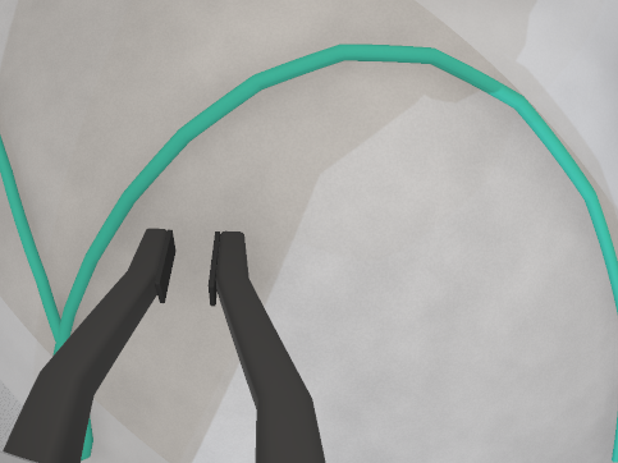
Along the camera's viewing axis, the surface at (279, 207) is 12.1 centimeters out.
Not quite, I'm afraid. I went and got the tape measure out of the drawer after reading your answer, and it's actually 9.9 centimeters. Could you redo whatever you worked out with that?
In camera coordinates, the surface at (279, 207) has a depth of 9.9 centimeters.
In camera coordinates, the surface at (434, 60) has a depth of 8.8 centimeters.
